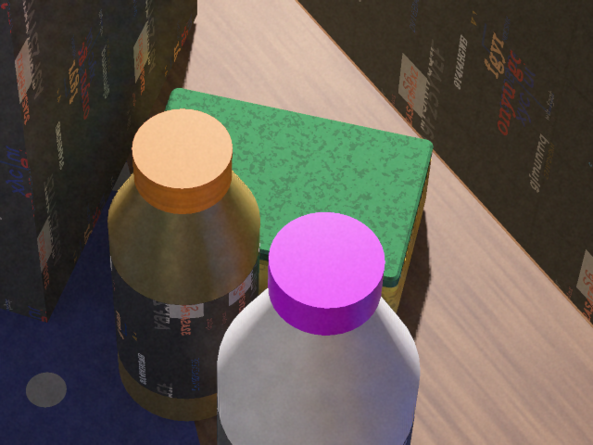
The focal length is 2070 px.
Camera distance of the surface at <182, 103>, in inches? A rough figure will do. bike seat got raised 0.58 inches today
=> approx. 29 inches
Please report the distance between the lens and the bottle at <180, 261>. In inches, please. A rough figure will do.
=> approx. 25 inches
